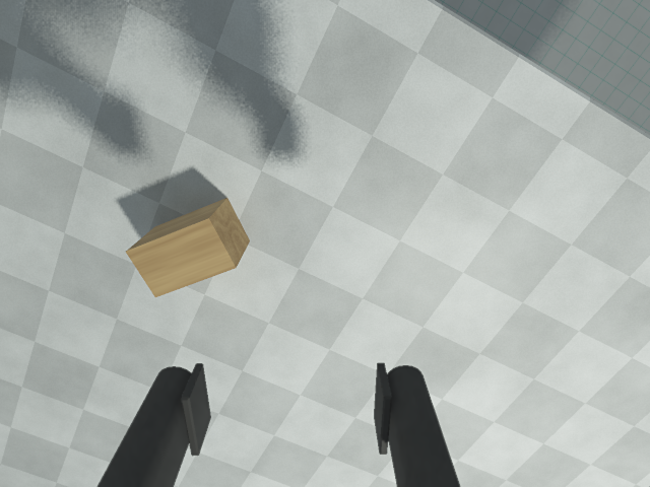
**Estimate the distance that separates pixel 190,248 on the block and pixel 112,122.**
8.4 cm

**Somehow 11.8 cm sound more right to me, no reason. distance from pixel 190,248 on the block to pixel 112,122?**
8.4 cm

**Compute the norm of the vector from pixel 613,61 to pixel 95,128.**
111 cm

